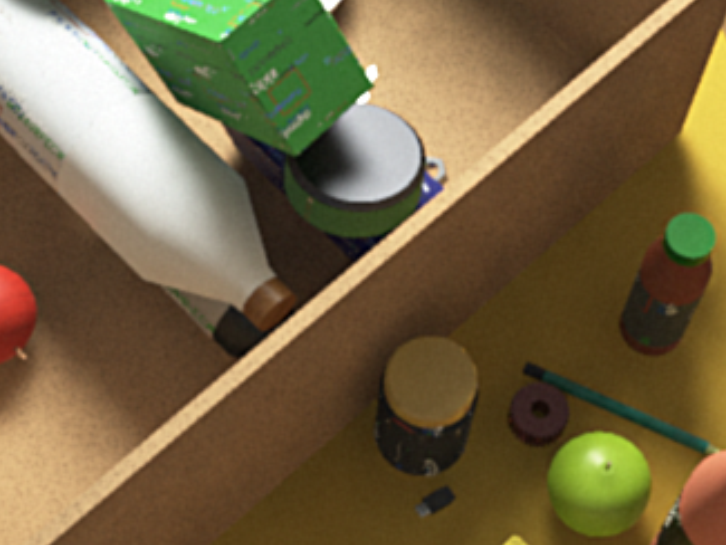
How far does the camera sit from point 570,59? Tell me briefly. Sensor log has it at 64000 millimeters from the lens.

That 64000 millimeters doesn't fit this picture. I'd estimate 1355 millimeters.

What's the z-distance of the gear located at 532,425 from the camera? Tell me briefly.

1217 millimeters or so.

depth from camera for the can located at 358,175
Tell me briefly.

I'd estimate 1137 millimeters.

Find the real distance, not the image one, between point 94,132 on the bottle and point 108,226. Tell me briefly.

It comes to 58 millimeters.

